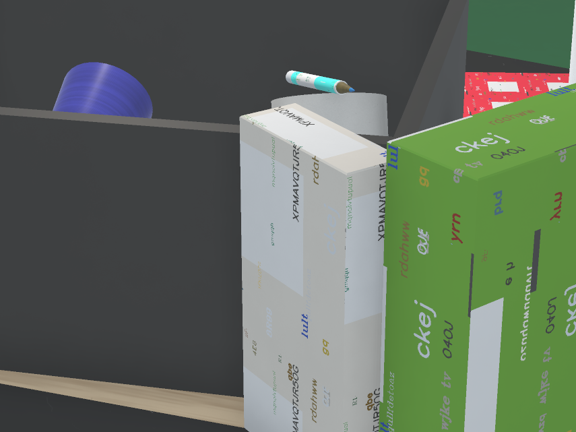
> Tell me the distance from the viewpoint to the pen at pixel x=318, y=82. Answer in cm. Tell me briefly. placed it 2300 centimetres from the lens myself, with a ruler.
Roughly 104.2 centimetres. The 2300 centimetres figure must have the wrong number or unit.
